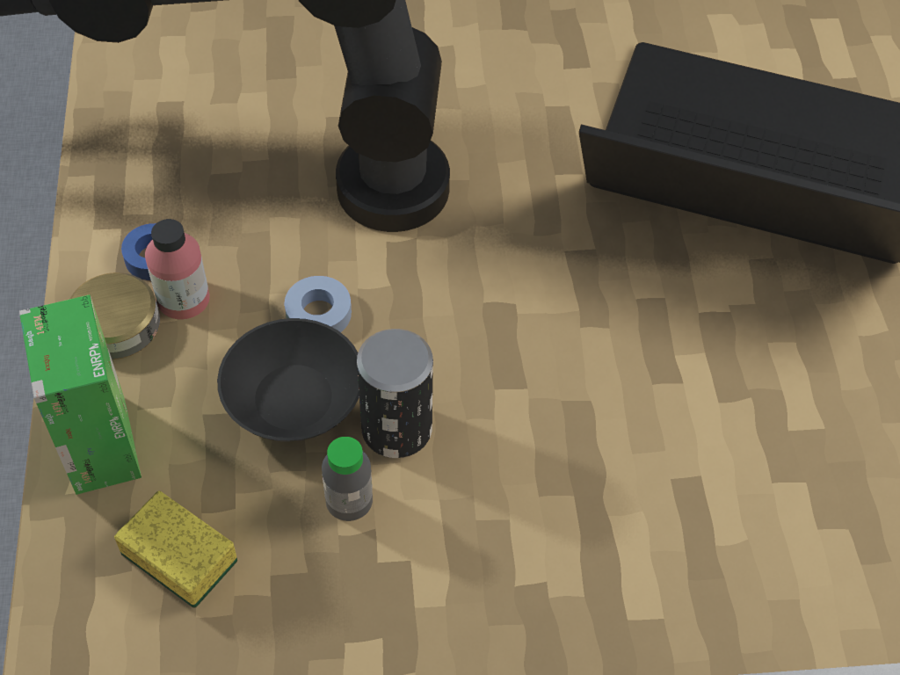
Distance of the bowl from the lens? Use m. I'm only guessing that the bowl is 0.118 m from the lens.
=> 1.295 m
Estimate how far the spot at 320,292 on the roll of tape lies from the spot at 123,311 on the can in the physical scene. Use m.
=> 0.191 m
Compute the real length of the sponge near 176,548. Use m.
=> 0.094 m
